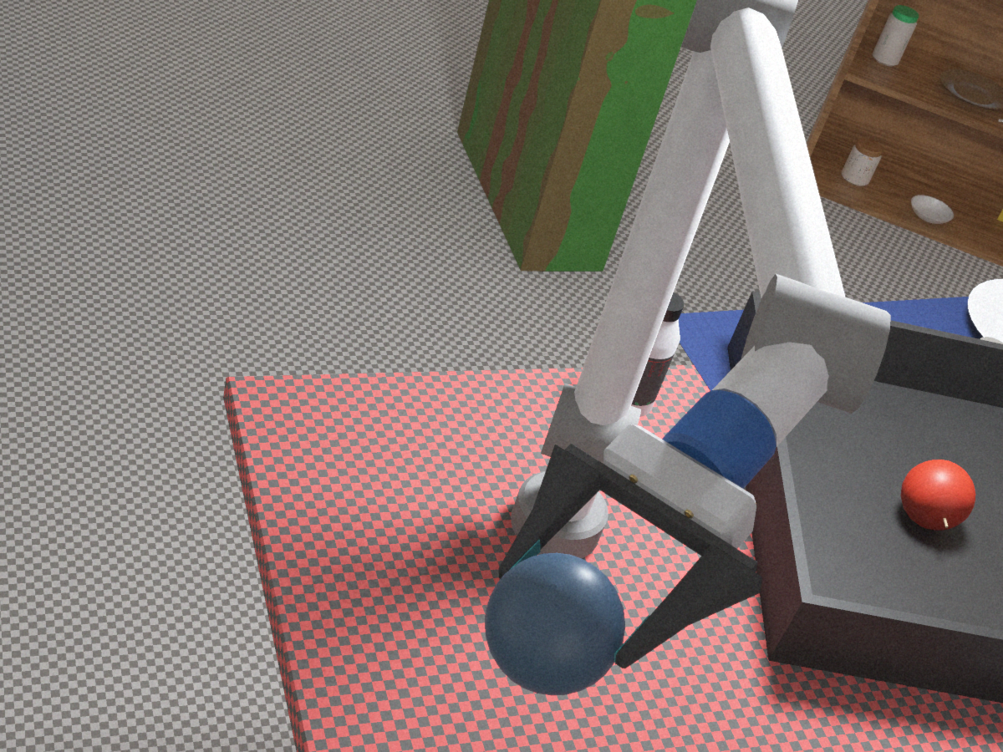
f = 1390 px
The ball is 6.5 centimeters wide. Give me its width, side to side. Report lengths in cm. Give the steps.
True size = 6.5 cm (your figure)
Answer: 6.5 cm
